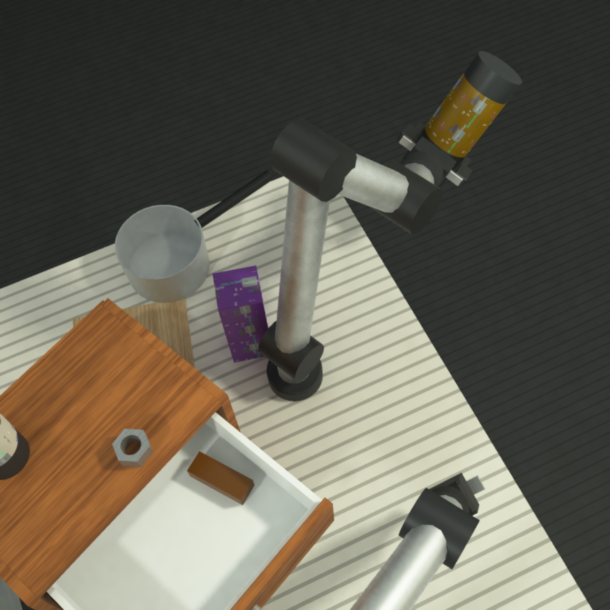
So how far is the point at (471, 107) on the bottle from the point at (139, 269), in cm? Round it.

72 cm

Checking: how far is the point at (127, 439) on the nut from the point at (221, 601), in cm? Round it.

22 cm

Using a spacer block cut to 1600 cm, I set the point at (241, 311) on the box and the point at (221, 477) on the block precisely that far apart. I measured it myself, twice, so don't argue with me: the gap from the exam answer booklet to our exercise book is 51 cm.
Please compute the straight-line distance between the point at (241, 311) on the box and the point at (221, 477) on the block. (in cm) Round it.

About 42 cm, going by the photo. Is 1600 cm a typo?

